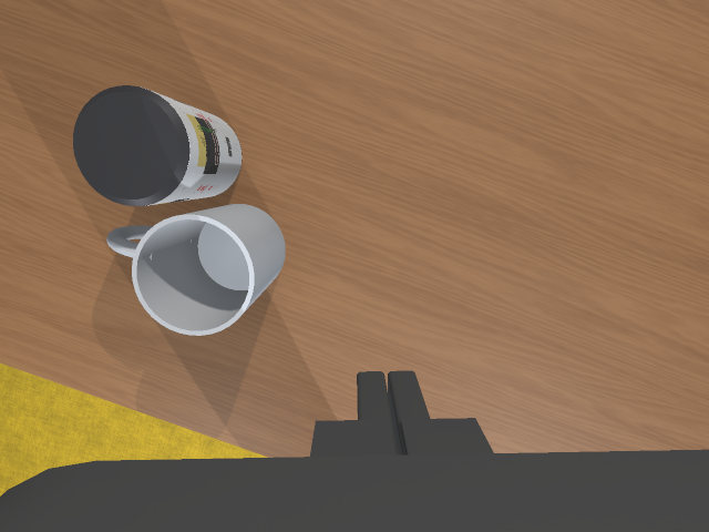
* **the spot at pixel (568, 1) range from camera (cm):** 35.7
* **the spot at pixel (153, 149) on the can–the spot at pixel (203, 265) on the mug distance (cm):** 14.8
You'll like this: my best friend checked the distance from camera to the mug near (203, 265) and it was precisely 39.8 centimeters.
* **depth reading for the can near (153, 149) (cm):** 26.6
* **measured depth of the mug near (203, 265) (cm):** 39.8
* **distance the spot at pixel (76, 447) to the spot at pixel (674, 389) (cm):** 147.9
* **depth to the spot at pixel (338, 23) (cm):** 36.4
